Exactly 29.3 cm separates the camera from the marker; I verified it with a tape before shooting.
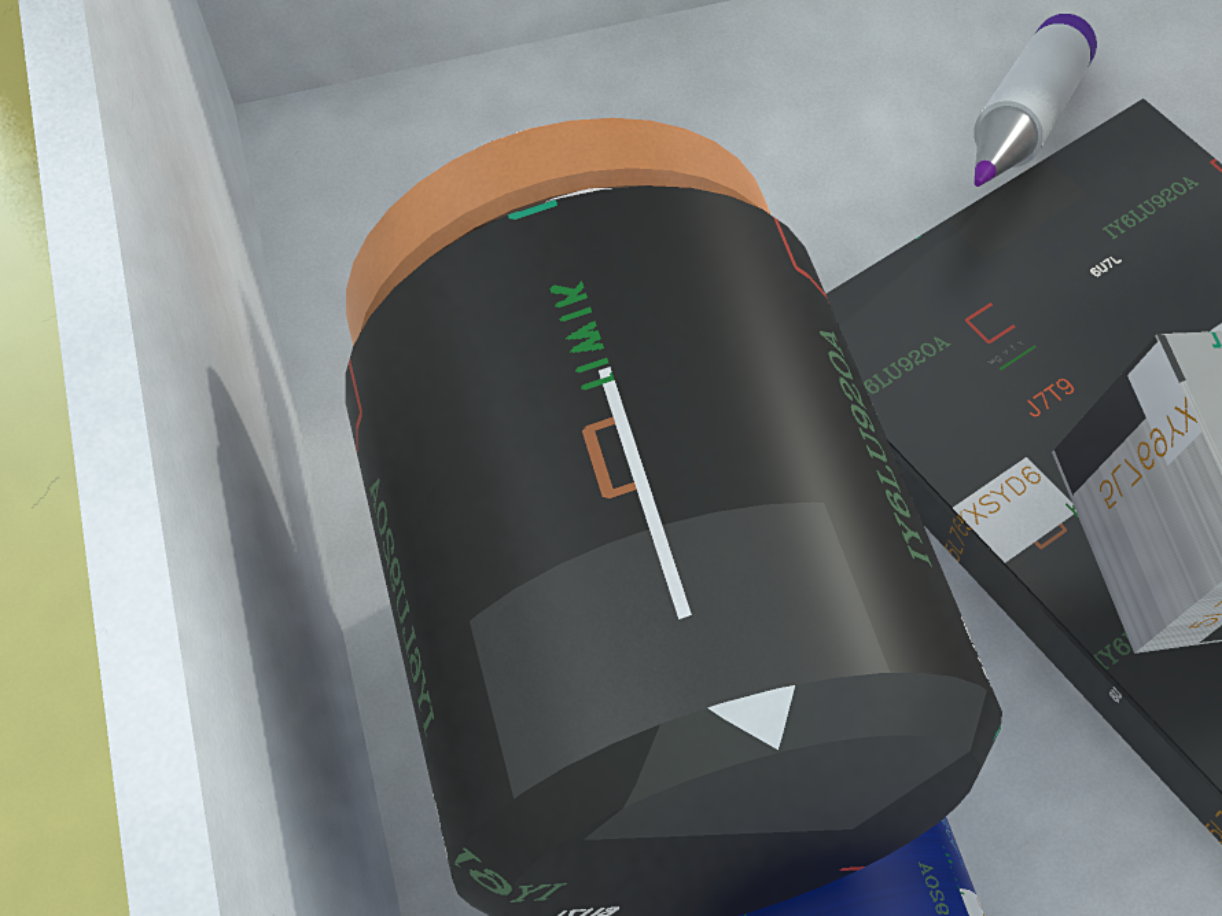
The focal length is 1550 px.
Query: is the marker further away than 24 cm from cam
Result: yes
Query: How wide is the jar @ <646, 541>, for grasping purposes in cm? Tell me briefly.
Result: 5.9 cm wide.
